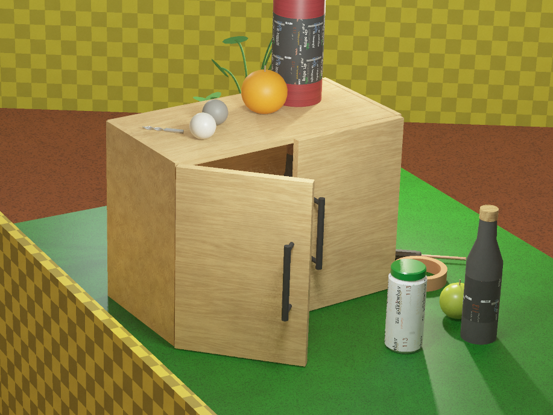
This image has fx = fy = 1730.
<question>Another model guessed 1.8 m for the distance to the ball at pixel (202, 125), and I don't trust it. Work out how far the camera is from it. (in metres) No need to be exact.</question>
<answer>2.8 m from the camera.</answer>
